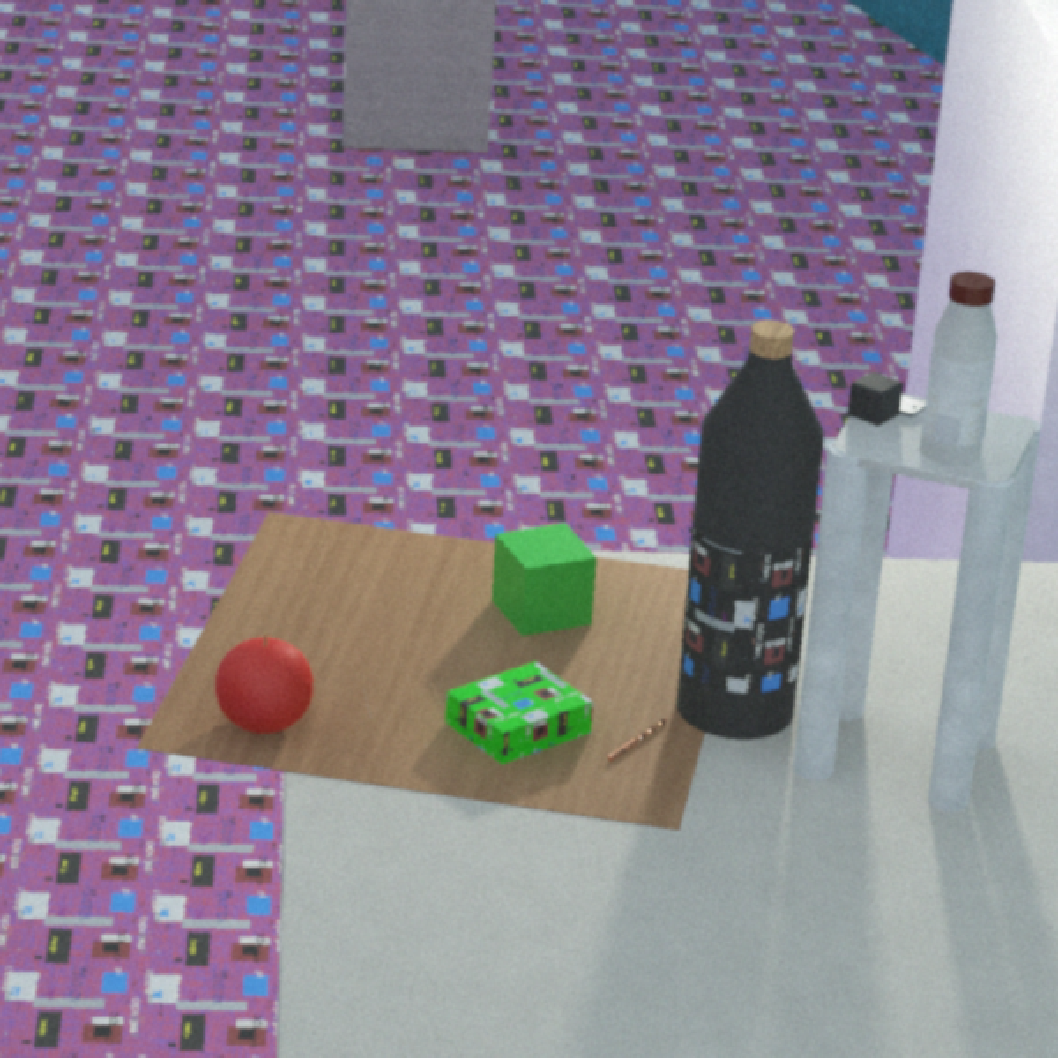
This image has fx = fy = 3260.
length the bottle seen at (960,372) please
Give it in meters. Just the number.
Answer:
0.13
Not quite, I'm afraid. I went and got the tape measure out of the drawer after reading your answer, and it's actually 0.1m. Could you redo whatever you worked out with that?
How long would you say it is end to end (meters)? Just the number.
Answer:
0.1
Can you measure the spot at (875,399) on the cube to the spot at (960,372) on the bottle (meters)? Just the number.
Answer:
0.07
